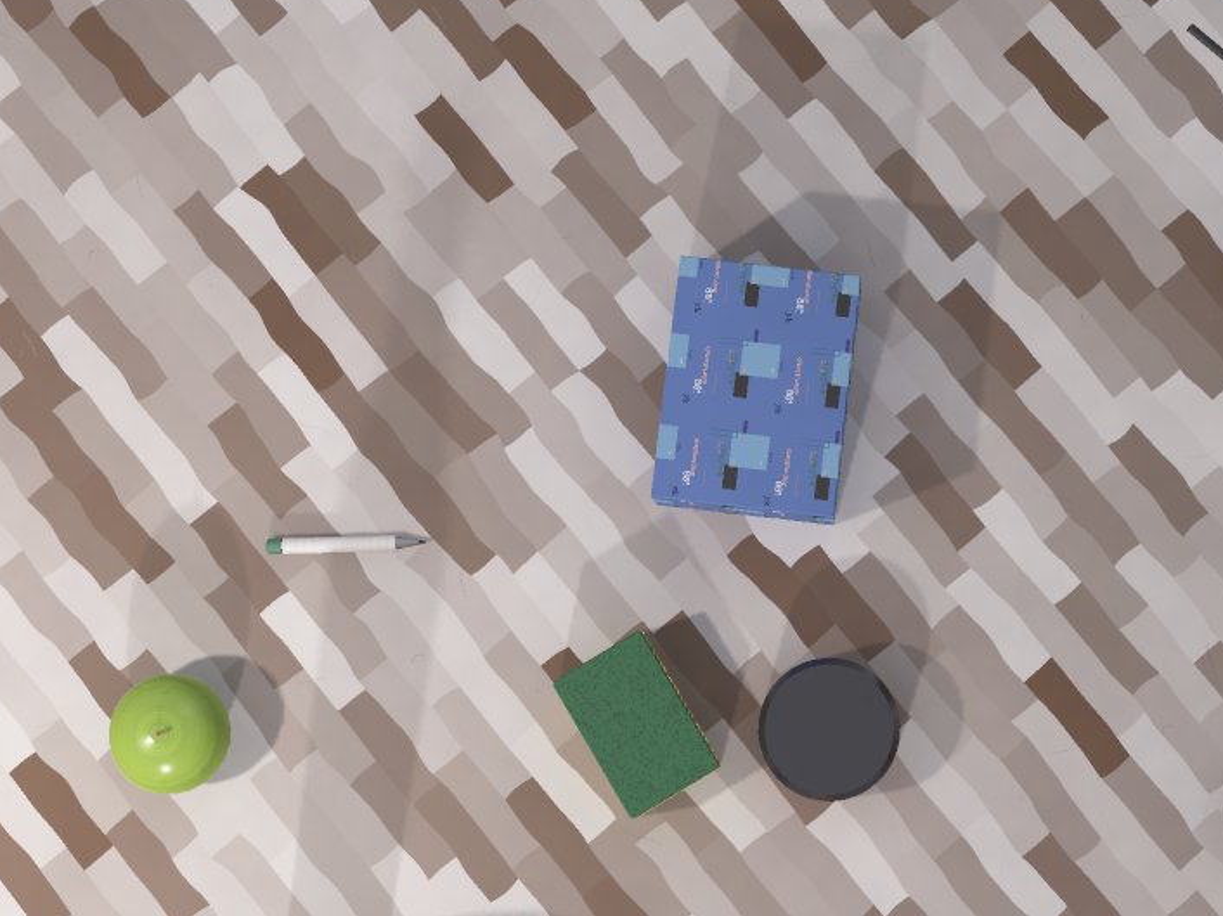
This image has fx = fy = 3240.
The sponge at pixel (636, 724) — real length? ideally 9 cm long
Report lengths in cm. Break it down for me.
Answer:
Distance ≈ 193.2 cm
Opposite edges: (596, 655), (677, 792)
Apparent span = √((677 − 596)² + (792 − 655)²) = 159 px
True span = distance × apparent span / focal length = 193.2 × 159 / 3240 = 9.5 cm
